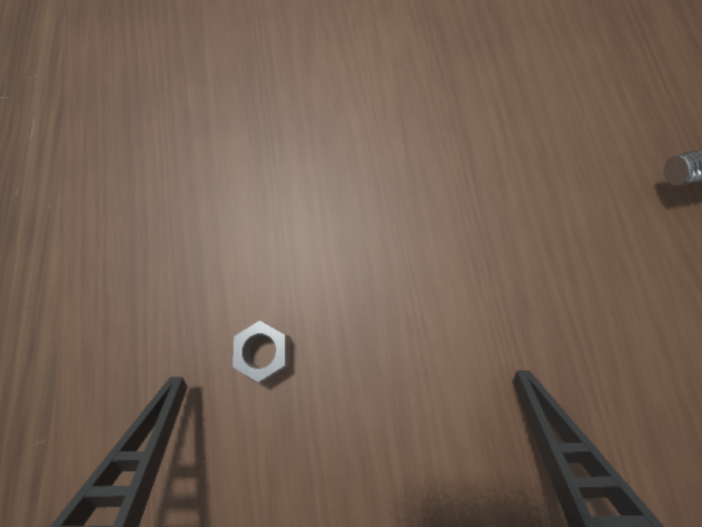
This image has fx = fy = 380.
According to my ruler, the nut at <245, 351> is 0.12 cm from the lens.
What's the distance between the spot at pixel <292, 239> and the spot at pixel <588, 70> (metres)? 0.128 metres
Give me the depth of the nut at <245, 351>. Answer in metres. That 0.12 cm doesn't fit this picture. I'd estimate 0.121 metres.
